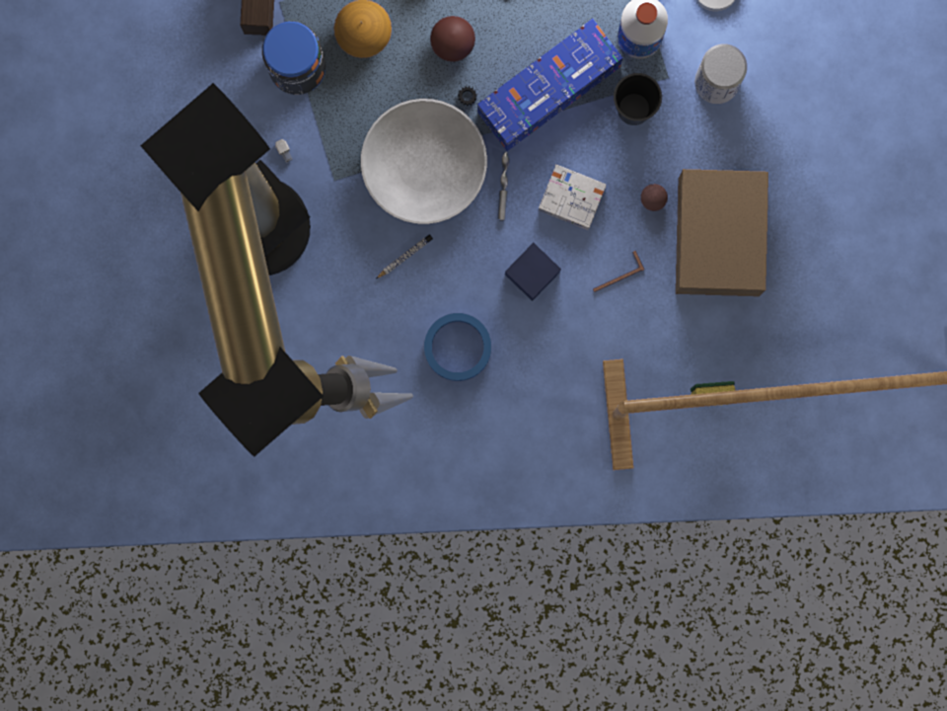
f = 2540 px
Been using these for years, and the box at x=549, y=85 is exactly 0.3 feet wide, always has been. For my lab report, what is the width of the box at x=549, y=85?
0.3 feet
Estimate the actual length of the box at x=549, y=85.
About 0.8 feet
